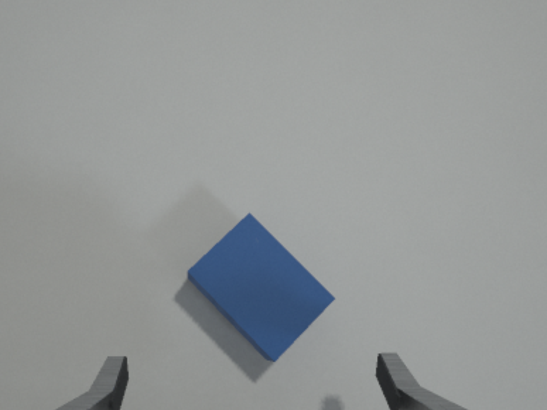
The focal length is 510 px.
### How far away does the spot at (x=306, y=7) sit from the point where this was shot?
roughly 25.2 centimeters

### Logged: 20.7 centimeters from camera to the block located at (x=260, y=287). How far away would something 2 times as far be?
41.4 centimeters

